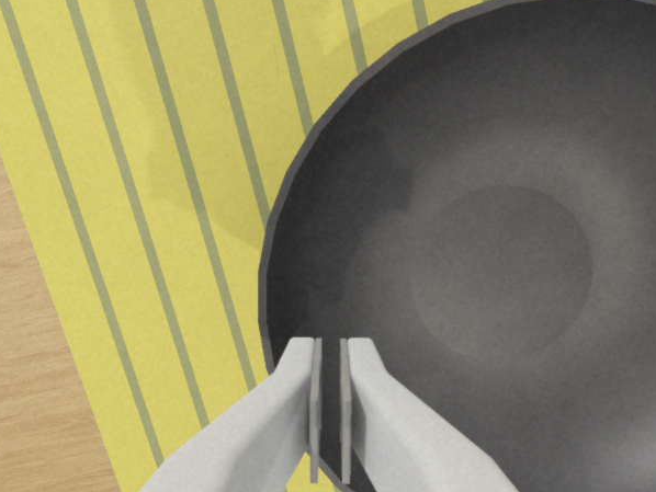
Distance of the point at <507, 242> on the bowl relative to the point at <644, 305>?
0.064 m

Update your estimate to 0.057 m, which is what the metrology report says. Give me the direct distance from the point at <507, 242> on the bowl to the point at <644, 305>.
0.057 m

